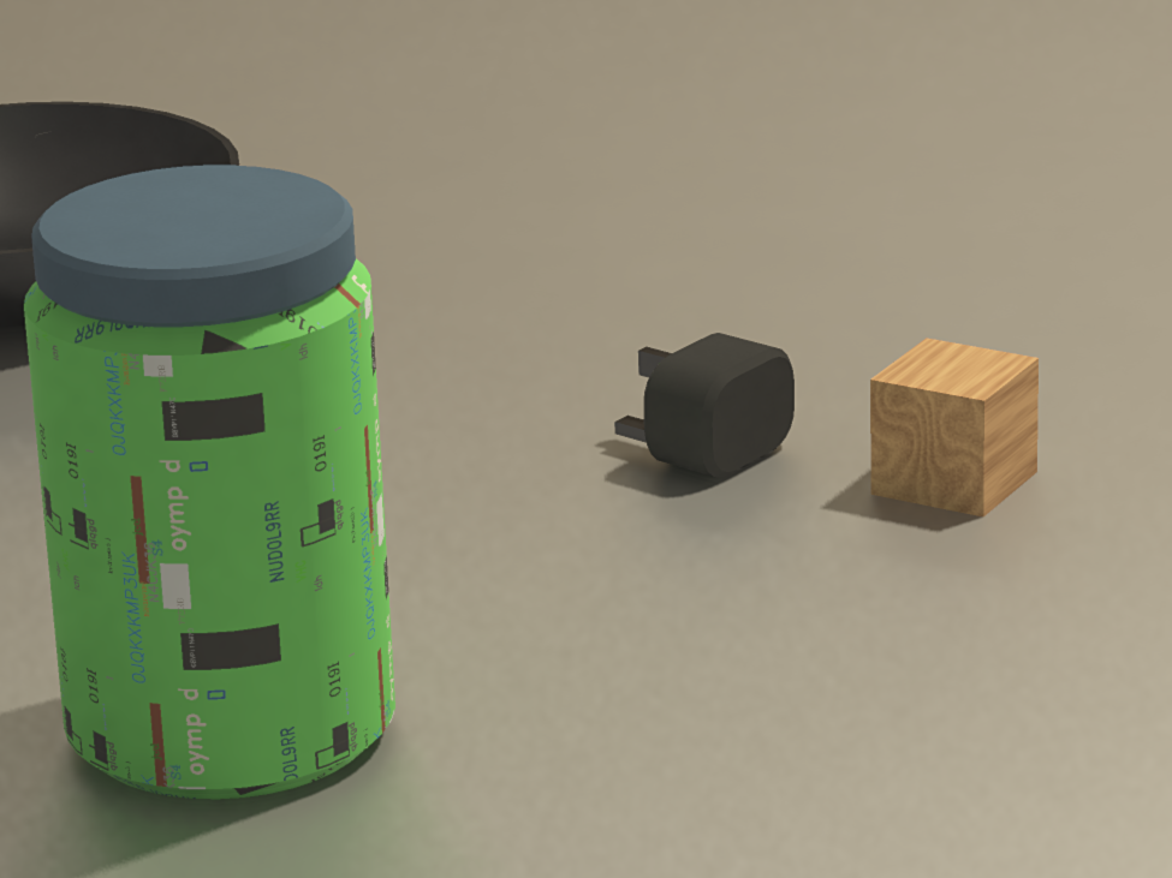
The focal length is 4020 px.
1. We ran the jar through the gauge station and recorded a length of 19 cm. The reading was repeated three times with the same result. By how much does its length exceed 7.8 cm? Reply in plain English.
It works out to 11.2 cm.
